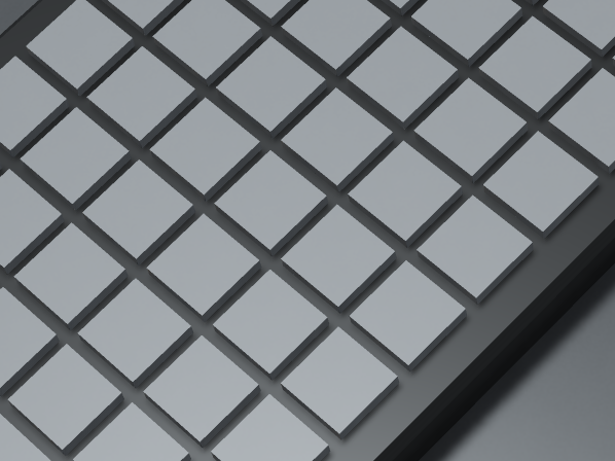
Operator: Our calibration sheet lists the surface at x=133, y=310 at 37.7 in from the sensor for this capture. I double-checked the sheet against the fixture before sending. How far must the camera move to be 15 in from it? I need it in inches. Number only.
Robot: 22.7
